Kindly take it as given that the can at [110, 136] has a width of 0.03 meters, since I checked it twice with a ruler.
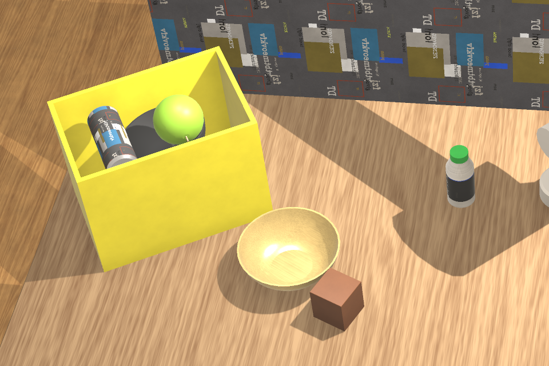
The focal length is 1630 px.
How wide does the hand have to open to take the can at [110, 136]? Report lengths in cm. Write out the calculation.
True span = 3.0 cm, as given
No estimate is needed, so the answer is 3.0 cm.
